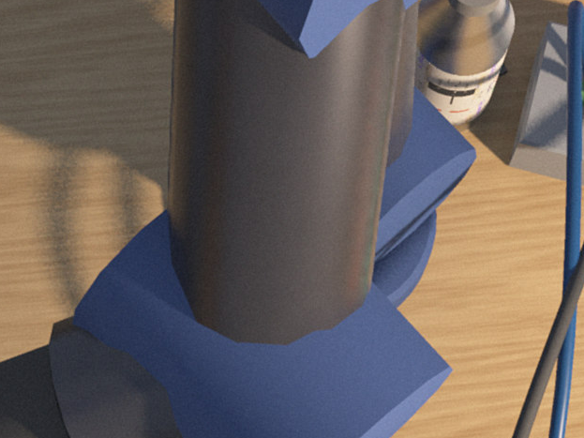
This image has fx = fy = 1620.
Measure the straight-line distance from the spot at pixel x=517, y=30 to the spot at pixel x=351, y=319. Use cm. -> Just about 50.3 centimetres.
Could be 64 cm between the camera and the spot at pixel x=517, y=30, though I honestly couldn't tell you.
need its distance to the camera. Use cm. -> Roughly 103.3 centimetres from the viewpoint.
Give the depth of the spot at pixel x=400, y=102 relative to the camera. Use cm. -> Maybe 70.1 centimetres.
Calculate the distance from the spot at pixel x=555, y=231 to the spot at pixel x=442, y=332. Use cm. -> Approximately 9.6 centimetres.
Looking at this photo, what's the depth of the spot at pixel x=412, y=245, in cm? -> It's about 95.4 centimetres away.
